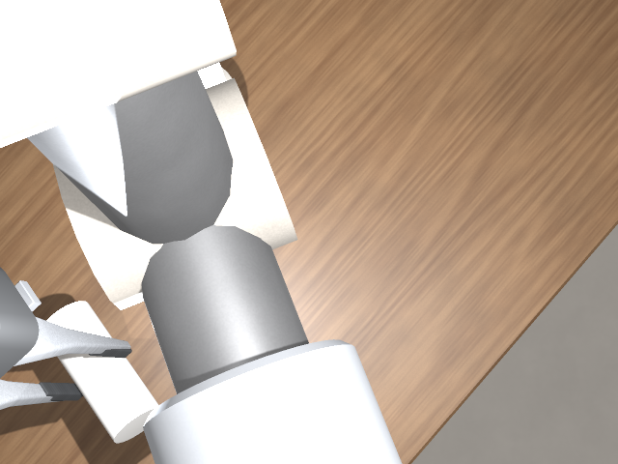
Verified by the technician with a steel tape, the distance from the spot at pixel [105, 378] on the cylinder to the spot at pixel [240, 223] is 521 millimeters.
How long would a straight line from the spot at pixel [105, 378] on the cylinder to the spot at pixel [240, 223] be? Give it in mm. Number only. 521
